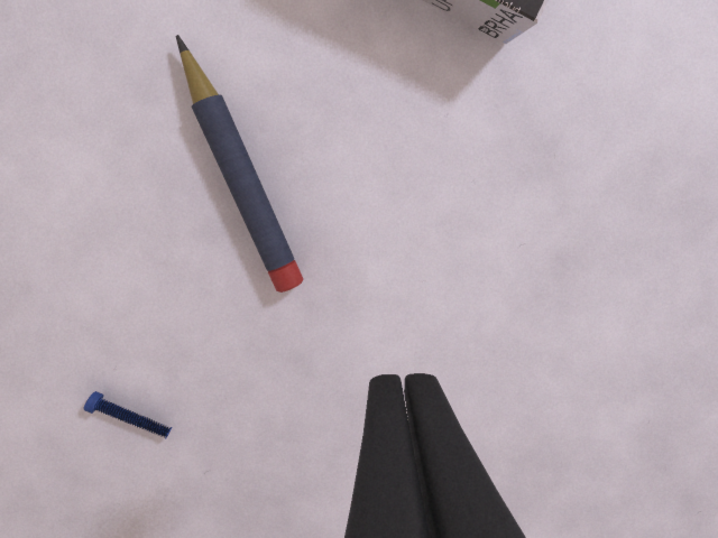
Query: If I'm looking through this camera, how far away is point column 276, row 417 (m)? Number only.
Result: 0.225
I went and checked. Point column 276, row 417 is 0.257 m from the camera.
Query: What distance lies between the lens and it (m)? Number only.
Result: 0.257
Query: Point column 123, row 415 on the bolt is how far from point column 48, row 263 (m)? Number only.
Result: 0.087
